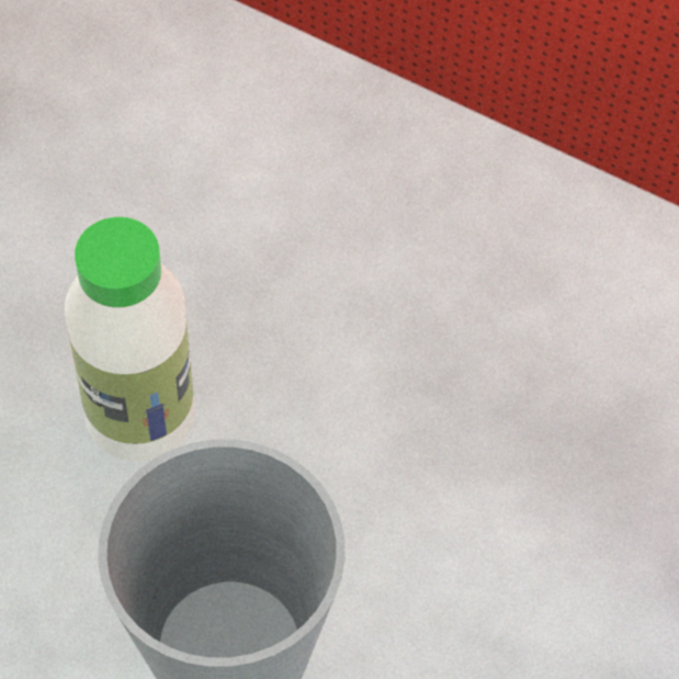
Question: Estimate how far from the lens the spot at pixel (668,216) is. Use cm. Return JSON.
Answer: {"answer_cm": 86.9}

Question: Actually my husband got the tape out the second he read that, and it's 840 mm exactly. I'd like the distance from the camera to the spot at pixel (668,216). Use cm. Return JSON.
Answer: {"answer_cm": 84}

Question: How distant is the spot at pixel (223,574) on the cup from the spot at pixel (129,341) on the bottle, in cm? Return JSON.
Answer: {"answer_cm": 9.9}

